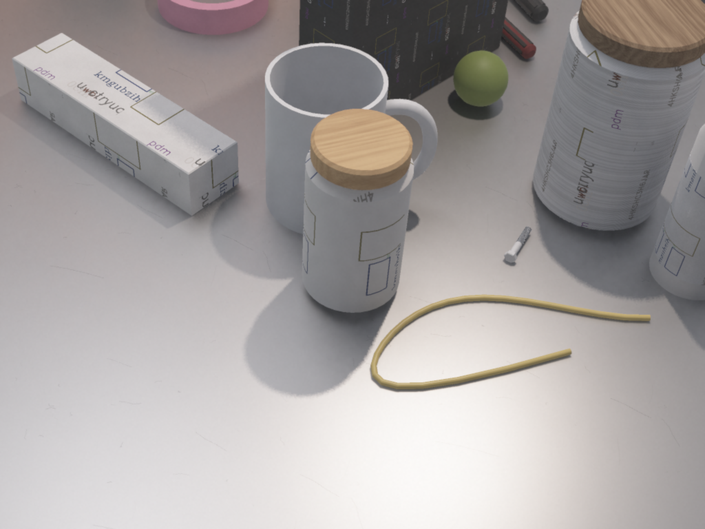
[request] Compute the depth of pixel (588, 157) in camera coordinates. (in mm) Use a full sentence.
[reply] Along the camera's viewing axis, pixel (588, 157) is 676 mm out.
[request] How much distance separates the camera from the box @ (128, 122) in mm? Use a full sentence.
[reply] Measured from the camera, the box @ (128, 122) is 714 mm away.
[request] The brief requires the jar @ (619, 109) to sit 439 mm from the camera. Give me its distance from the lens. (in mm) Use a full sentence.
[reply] The jar @ (619, 109) has a depth from the camera of 642 mm.
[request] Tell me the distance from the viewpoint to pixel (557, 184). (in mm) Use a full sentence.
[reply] The depth at pixel (557, 184) is 709 mm.
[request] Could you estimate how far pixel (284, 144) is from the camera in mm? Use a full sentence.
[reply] The range from the camera to pixel (284, 144) is 656 mm.
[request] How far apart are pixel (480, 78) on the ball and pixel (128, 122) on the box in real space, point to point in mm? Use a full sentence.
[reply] Measured point to point, pixel (480, 78) on the ball and pixel (128, 122) on the box are 265 mm apart.
